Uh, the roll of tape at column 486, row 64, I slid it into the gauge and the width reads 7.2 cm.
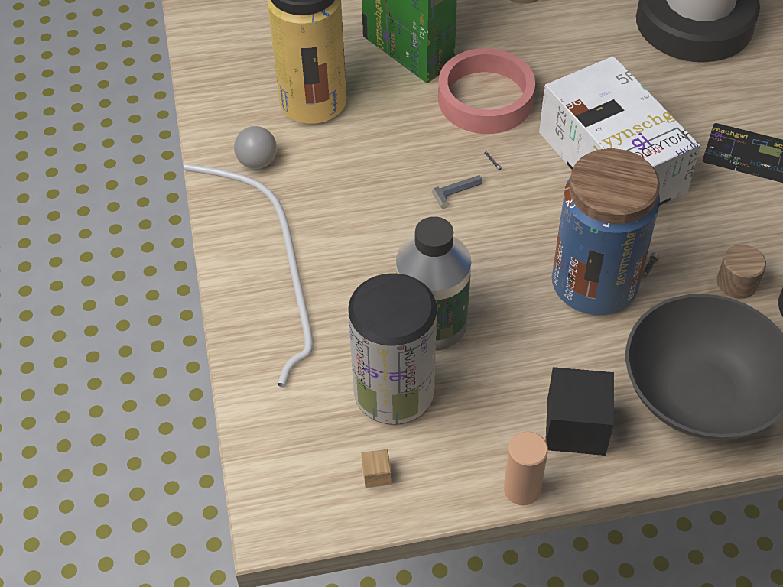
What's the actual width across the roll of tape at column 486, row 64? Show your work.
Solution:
True size ≈ 7.2 cm (your figure)
Answer: 7.2 cm
